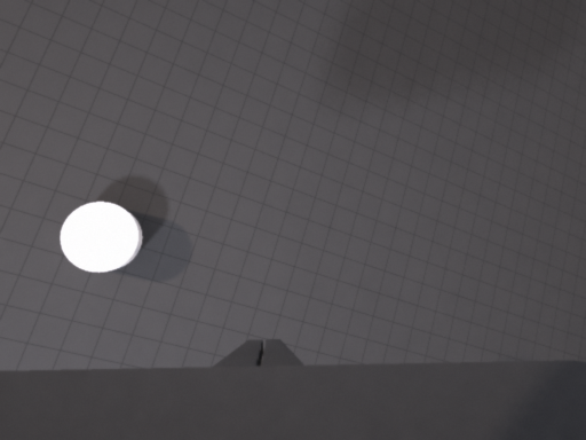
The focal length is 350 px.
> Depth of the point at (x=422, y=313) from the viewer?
Approx. 31.3 cm.
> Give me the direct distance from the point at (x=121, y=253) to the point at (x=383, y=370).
Approx. 20.9 cm.
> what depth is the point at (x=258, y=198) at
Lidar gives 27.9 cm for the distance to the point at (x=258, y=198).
27.9 cm.
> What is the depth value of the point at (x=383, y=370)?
Approx. 6.4 cm.
